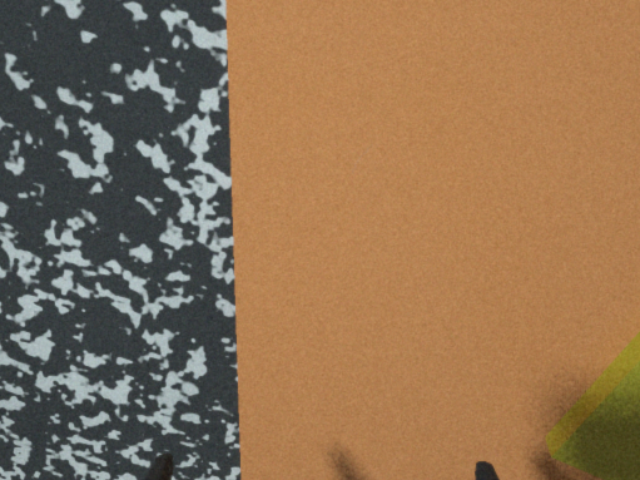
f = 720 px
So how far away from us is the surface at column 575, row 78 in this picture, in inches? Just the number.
6.3
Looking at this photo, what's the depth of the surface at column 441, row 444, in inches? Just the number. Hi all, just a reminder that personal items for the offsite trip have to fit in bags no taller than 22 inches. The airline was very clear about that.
8.5
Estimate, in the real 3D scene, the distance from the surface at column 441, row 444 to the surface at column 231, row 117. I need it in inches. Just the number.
4.6
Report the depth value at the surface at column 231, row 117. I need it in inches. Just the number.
6.7
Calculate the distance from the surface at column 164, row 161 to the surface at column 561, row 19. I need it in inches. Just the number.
3.9
